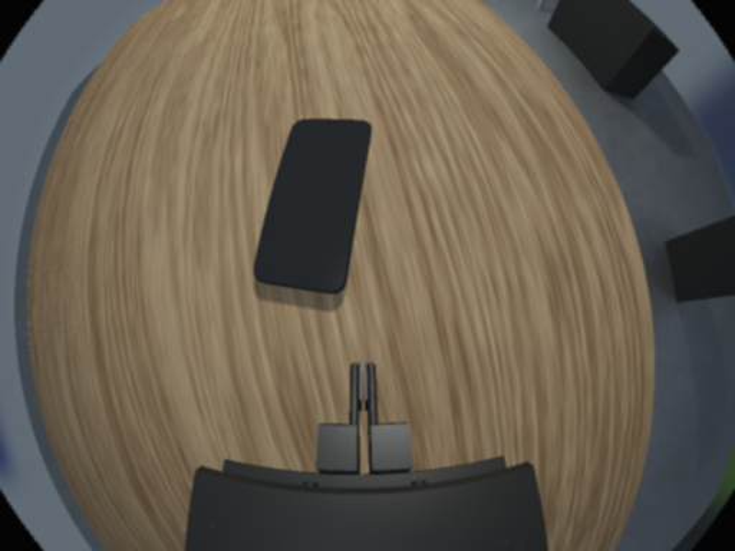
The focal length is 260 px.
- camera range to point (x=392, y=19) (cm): 25
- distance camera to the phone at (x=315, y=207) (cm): 20
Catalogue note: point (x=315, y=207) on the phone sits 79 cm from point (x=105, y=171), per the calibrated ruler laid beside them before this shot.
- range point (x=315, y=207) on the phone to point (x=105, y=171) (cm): 79
